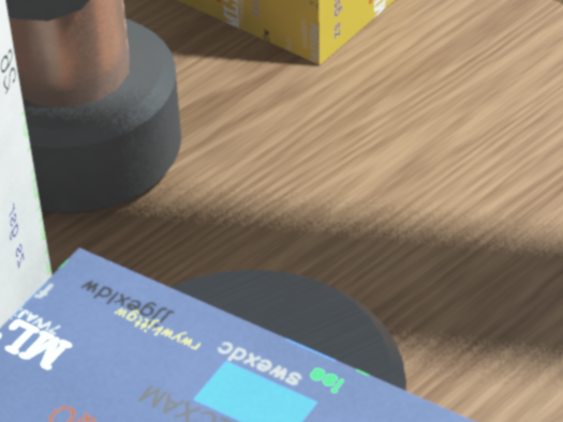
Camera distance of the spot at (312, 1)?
598 millimeters
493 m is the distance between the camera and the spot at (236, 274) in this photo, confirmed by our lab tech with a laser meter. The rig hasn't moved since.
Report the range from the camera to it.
I think there's been a mix-up: it looks like 493 millimeters, not 493 m.
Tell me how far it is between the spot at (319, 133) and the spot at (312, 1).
46 millimeters
